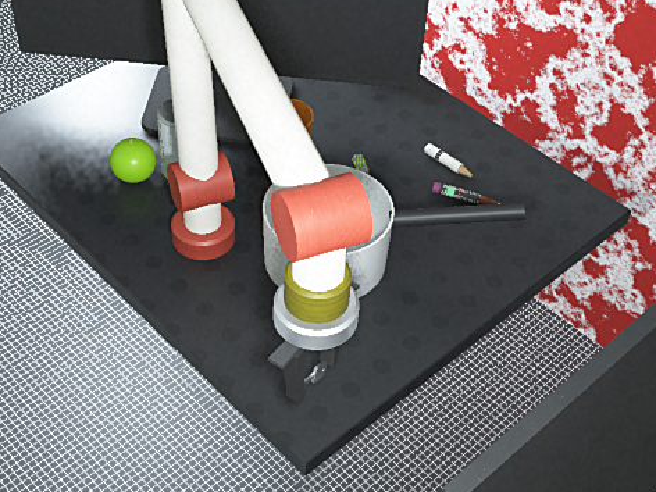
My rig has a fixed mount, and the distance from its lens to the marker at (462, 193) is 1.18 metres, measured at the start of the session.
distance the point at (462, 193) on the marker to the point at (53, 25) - 0.51 metres.
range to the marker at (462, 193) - 1.18 metres.
